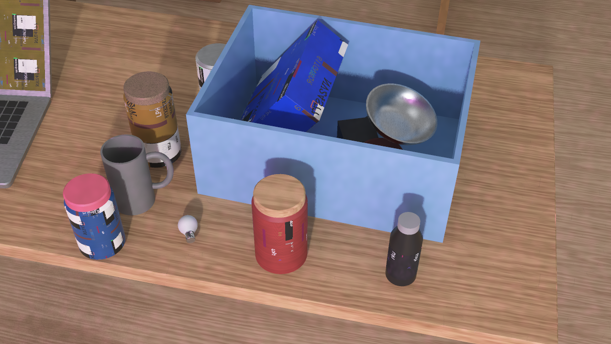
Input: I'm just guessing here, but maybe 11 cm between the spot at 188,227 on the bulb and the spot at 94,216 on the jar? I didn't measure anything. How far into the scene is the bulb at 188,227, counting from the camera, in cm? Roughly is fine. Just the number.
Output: 113
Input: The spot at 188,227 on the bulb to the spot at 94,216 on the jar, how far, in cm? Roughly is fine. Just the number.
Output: 15
